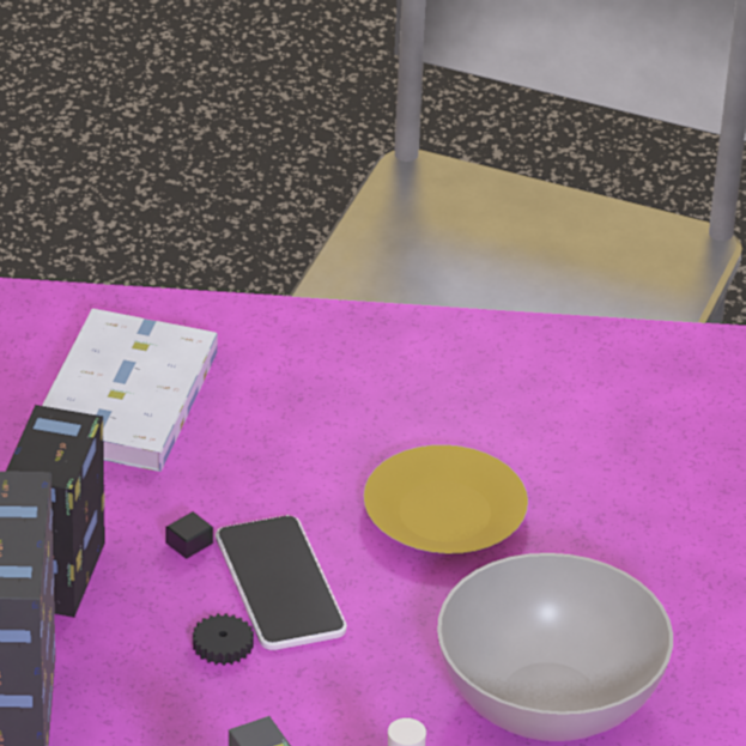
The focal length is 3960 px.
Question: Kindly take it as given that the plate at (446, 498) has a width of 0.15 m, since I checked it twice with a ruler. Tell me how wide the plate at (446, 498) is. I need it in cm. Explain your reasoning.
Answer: Real size ≈ 15.0 cm (from the question)
So the width is 15.0 cm.
